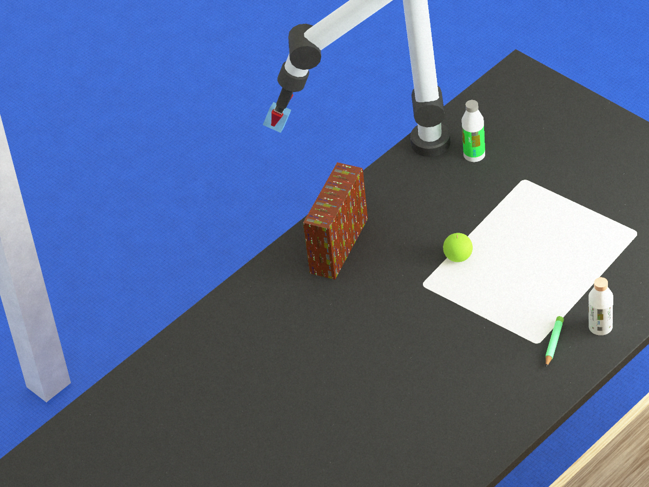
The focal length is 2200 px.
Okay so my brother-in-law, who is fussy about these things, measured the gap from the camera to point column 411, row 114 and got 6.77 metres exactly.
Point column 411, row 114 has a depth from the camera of 6.77 metres.
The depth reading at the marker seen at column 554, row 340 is 4.86 metres.
